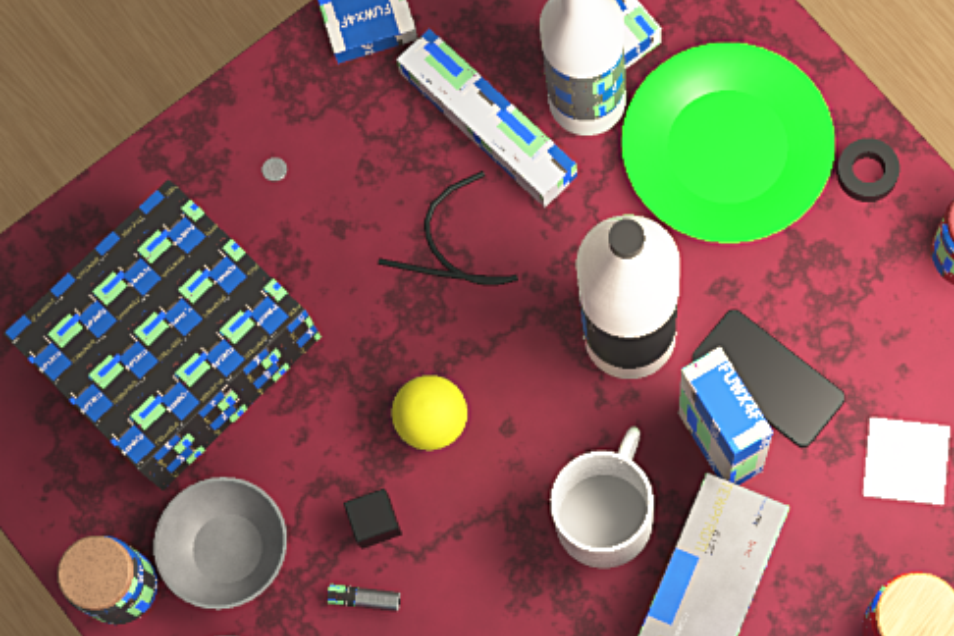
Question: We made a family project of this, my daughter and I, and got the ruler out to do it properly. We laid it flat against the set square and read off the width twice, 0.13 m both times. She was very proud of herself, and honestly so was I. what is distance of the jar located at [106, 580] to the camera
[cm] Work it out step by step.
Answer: True size ≈ 7.0 cm
Edge pixels: (87, 614), (127, 544)
Apparent size = √((127 - 87)² + (614 - 544)²) = 81 px
Focal length ≈ 2110 px
Depth = focal length · true size / apparent size = 2110 · 7.0 / 81 = 182.3 cm
